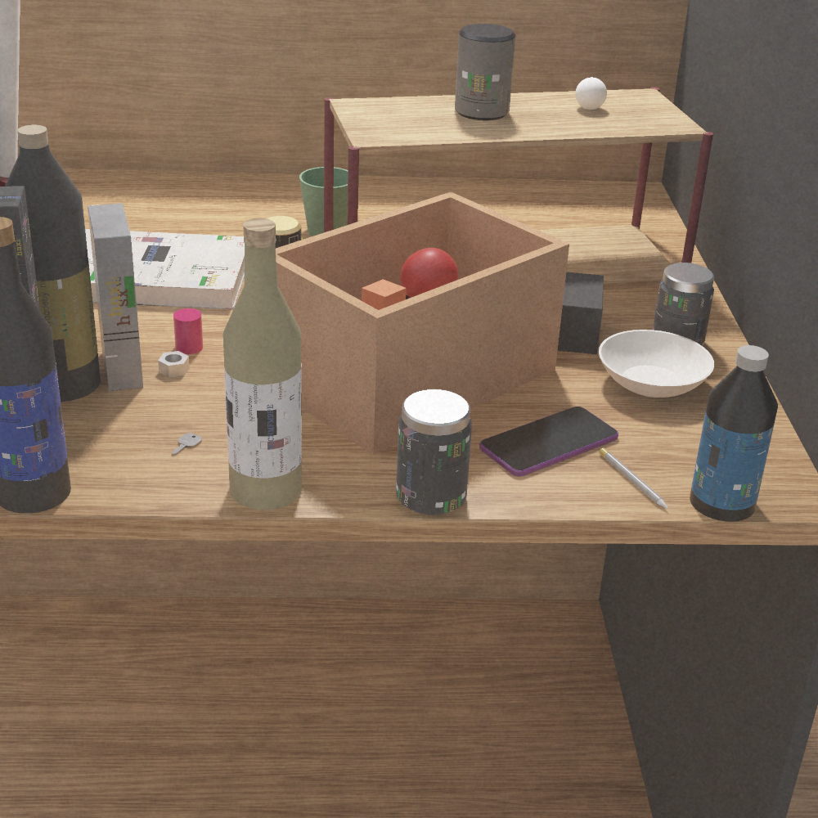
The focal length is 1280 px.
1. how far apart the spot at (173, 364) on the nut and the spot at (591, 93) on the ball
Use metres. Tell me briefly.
Around 0.67 metres.
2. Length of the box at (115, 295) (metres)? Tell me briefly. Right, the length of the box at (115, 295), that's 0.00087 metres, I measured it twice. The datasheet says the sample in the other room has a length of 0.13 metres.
I think there's been a mix-up: it looks like 0.21 metres, not 0.00087 metres.
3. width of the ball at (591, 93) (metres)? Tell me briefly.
Looks like 0.04 metres.
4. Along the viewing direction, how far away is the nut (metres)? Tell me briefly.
The nut sits about 1.53 metres away.
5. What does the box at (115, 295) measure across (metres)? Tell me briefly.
Looks like 0.04 metres.
